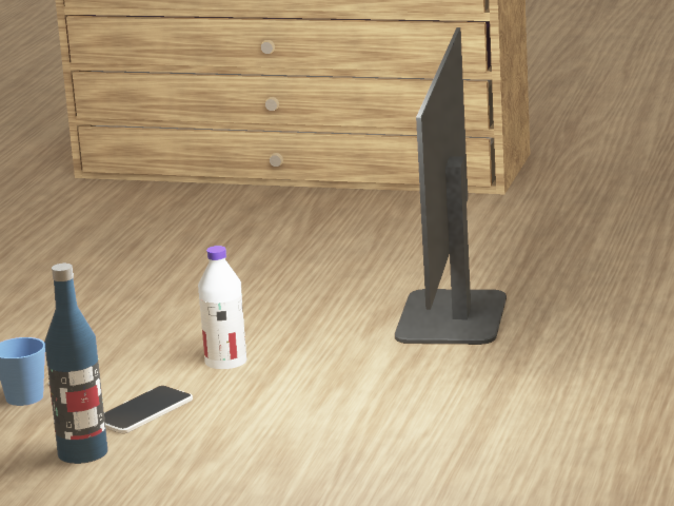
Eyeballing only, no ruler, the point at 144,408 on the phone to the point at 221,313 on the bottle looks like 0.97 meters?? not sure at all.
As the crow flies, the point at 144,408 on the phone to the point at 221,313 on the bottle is 0.21 meters.
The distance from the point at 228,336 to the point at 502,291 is 0.52 meters.
